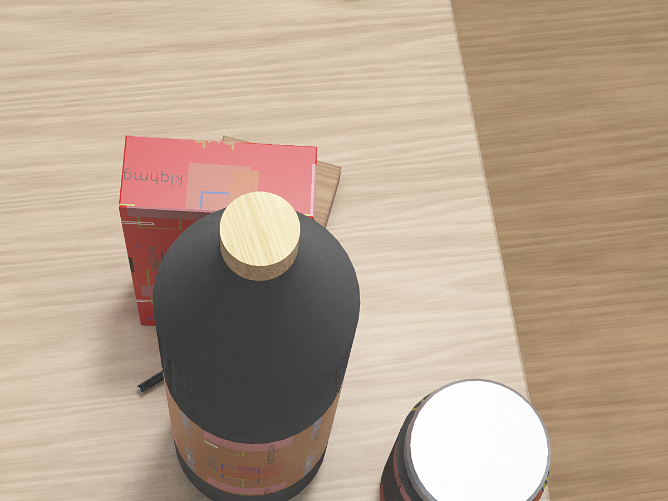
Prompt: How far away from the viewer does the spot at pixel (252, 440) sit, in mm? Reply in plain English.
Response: The camera sees the spot at pixel (252, 440) at a depth of 660 mm.

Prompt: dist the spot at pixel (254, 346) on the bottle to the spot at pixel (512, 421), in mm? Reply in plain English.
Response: The 3D distance between the spot at pixel (254, 346) on the bottle and the spot at pixel (512, 421) comes to 195 mm.

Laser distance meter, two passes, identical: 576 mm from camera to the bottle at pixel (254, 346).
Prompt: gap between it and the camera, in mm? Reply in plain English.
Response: The distance between the lens and the bottle at pixel (254, 346) is 576 mm.

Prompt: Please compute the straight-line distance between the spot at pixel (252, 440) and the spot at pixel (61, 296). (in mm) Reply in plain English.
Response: The straight-line distance between the spot at pixel (252, 440) and the spot at pixel (61, 296) is 234 mm.

